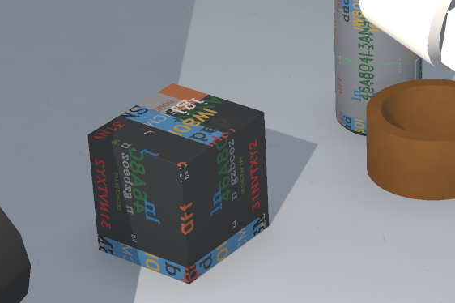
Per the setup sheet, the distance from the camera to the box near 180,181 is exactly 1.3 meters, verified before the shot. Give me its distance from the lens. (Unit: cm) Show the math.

Distance from the camera = 130.0 cm (given)
So the depth is 130.0 cm.
